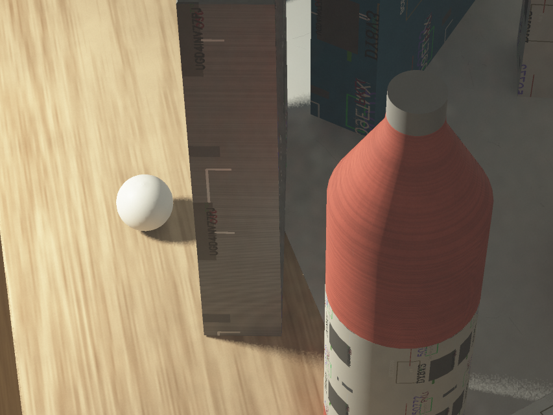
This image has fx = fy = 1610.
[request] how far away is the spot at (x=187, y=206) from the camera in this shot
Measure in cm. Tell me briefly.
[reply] Somewhere near 115.1 cm.
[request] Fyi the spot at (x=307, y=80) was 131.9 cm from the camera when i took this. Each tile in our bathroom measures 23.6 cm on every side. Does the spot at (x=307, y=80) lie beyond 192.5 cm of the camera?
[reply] no
